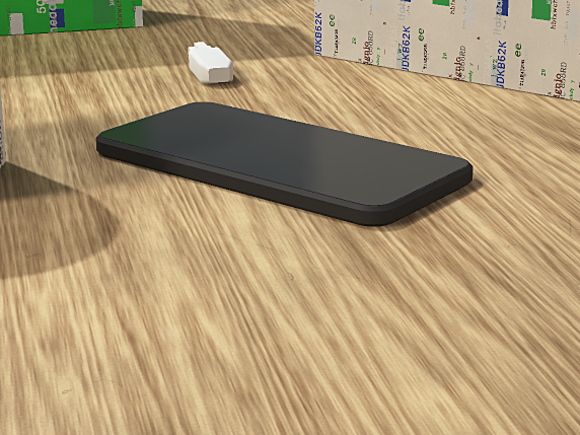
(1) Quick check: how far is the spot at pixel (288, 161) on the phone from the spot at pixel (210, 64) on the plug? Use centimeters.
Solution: ~15 cm
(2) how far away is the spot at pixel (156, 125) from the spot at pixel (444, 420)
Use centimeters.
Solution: ~26 cm
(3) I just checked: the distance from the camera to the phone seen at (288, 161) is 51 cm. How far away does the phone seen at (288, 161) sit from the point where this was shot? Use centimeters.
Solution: 51 cm
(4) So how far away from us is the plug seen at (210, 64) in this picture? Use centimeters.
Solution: ~64 cm
